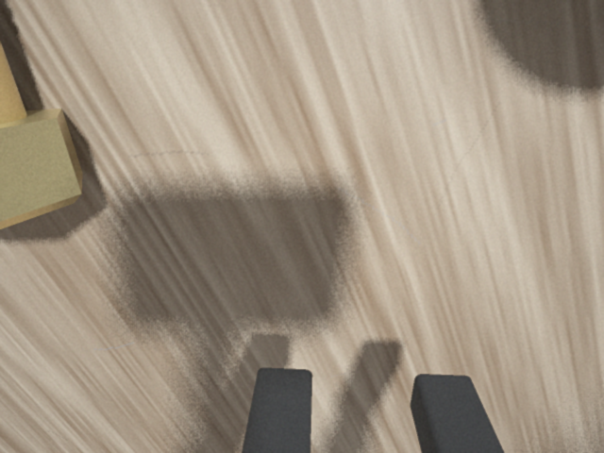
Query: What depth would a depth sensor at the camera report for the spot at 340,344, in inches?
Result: 4.5 in
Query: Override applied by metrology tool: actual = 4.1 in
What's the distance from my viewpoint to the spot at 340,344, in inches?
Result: 4.1 in
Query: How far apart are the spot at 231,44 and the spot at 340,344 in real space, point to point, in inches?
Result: 3 in
